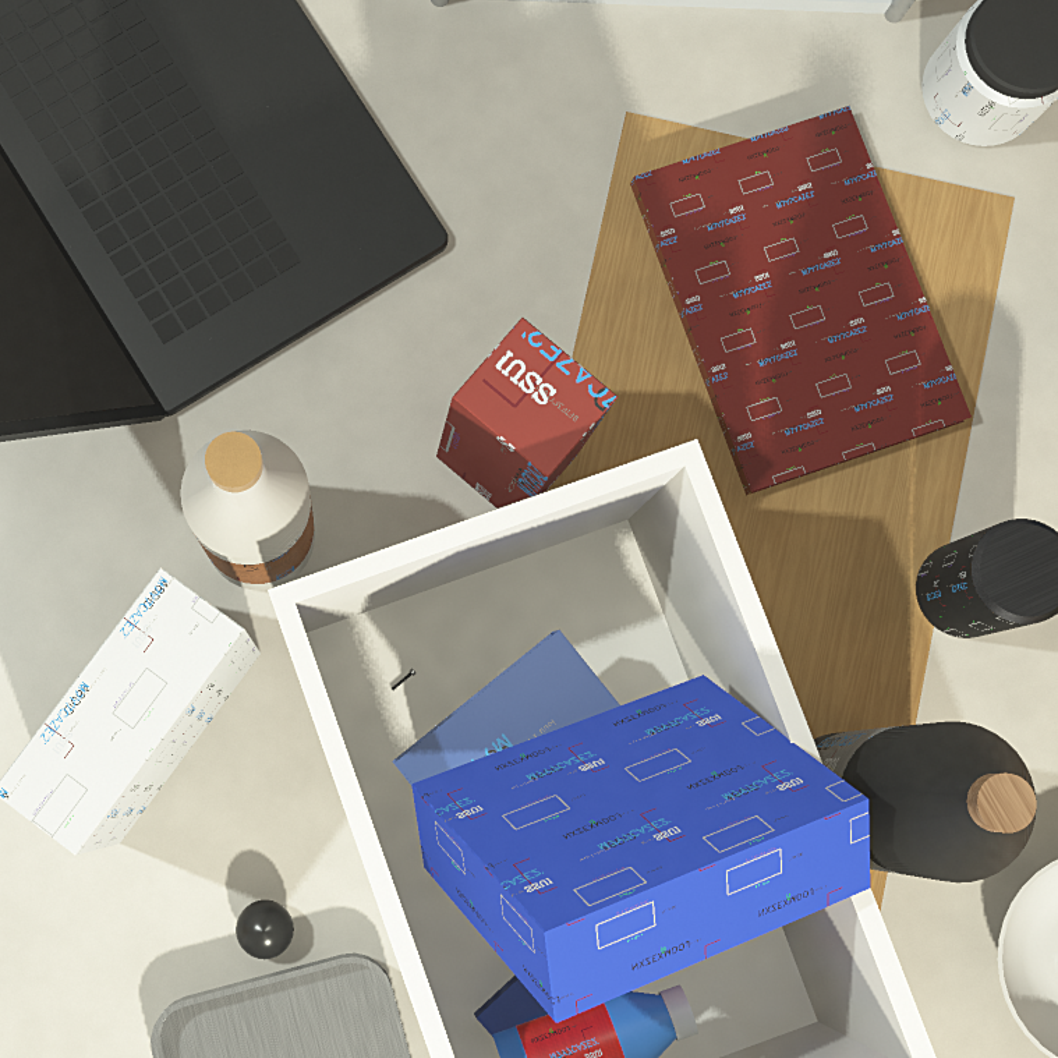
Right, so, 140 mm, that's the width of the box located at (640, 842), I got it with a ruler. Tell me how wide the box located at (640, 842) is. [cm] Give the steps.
Physical size ≈ 14.0 cm, as given
So the width is 14.0 cm.
